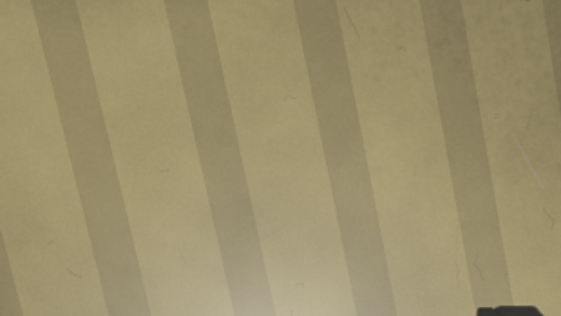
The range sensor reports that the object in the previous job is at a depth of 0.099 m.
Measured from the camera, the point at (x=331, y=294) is 0.257 m away.
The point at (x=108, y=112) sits 0.241 m from the camera.
